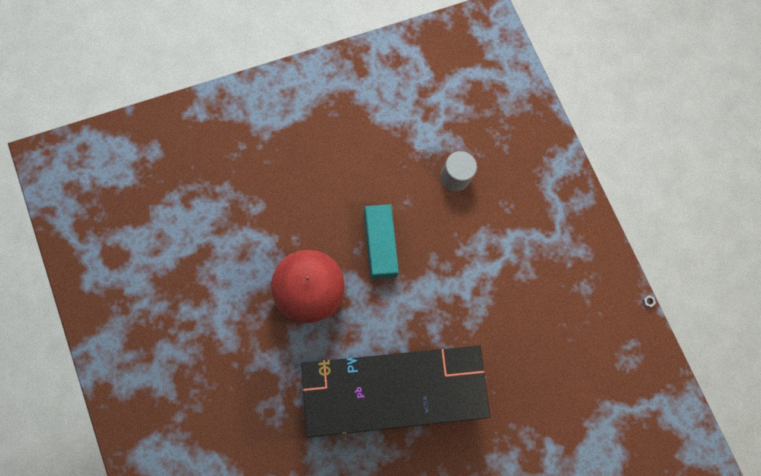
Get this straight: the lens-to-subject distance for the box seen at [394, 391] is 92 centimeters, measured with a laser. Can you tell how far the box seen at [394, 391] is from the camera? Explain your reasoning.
Distance ≈ 92.0 cm (your figure)
There's nothing to calculate: the depth is 92.0 cm.
